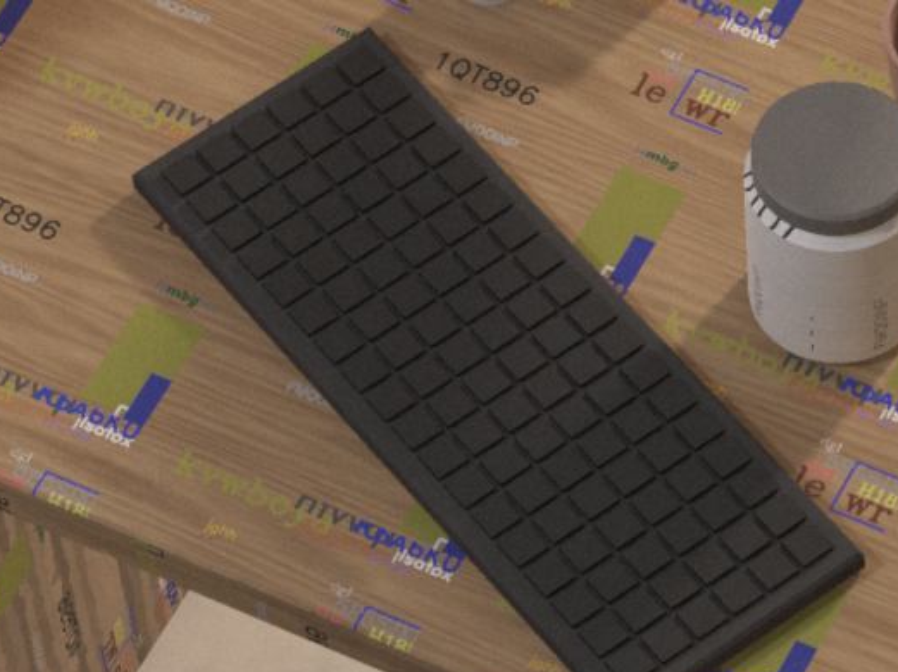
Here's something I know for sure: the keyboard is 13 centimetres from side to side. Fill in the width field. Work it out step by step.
Physical span ≈ 13.0 cm, as given
No estimate is needed, so the answer is 13.0 cm.
